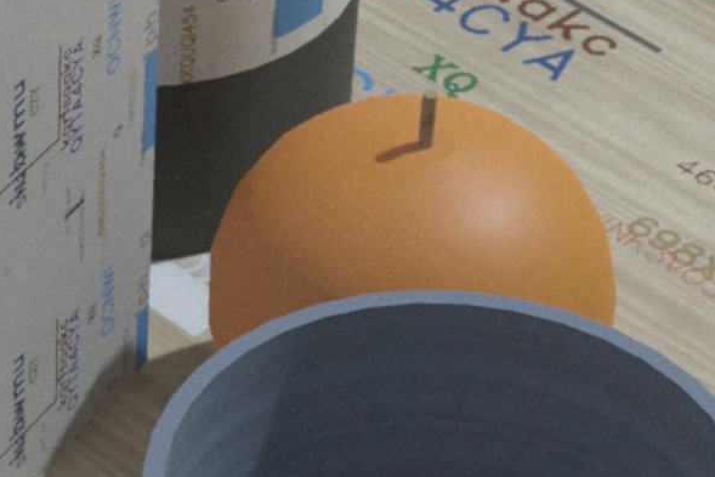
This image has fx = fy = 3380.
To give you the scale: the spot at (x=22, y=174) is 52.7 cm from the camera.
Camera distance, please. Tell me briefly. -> 52.7 cm, going by the figure you gave.
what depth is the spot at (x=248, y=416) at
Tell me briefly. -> 49.3 cm.
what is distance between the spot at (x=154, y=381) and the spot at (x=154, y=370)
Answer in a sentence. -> I get 0.3 cm.
